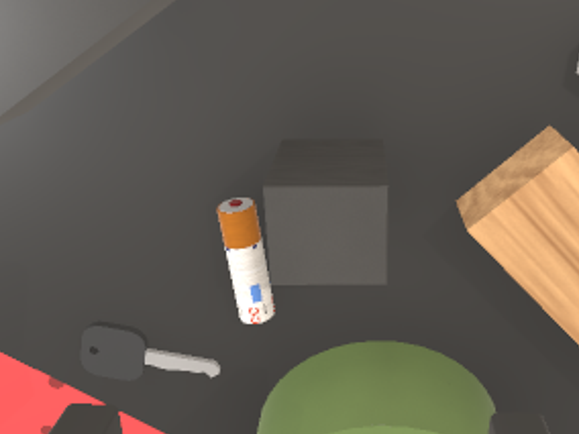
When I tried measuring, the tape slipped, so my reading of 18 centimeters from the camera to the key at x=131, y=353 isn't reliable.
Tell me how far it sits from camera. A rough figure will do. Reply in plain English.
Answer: The distance between the lens and the key at x=131, y=353 is 26 centimeters.
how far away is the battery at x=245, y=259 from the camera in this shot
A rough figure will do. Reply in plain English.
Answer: The battery at x=245, y=259 sits 22 centimeters from the camera.
